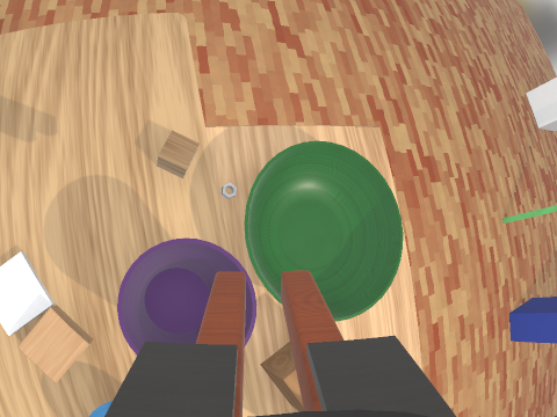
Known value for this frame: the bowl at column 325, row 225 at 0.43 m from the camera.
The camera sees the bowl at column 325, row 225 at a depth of 0.43 m.
